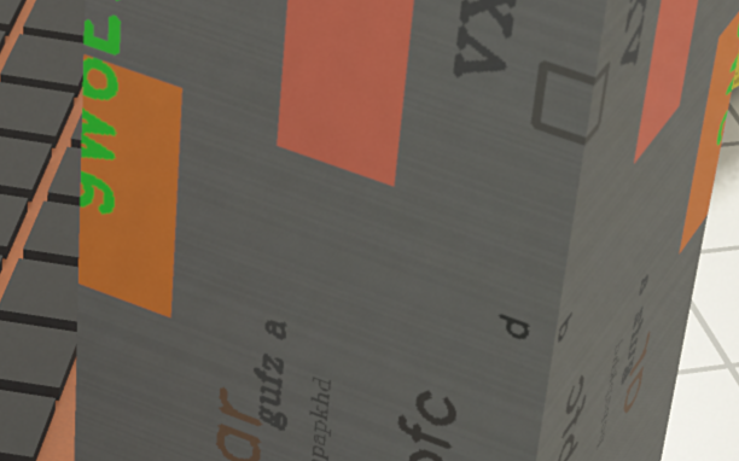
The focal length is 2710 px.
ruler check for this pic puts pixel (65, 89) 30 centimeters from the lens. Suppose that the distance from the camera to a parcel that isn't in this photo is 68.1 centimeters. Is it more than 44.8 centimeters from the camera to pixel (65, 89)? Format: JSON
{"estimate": false}

